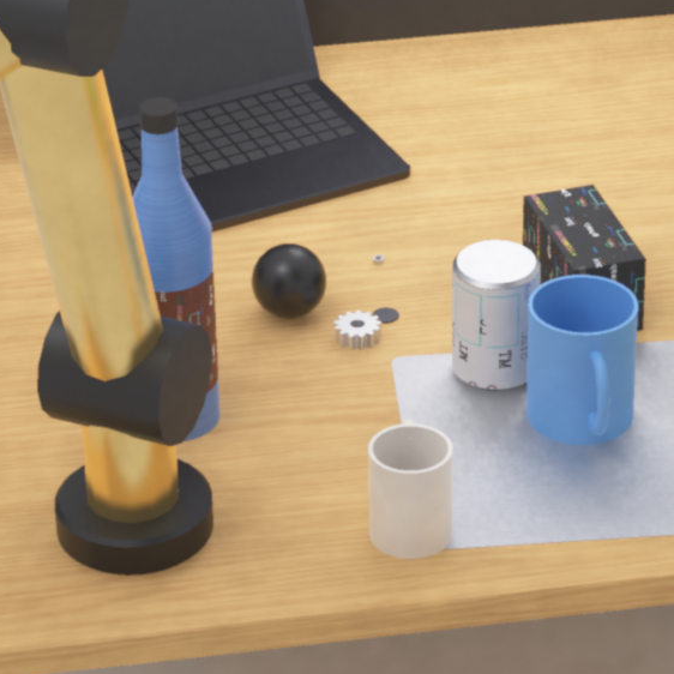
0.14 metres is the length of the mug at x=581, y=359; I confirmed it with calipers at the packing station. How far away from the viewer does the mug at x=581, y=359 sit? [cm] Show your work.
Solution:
True size = 14.0 cm, as given
Endpoints: (580, 444), (583, 275)
Apparent size = √((583 - 580)² + (444 - 275)²) = 169 px
Focal length ≈ 3130 px
Distance from the camera = focal length × true size / apparent size = 3130 × 14.0 / 169 = 259.3 cm
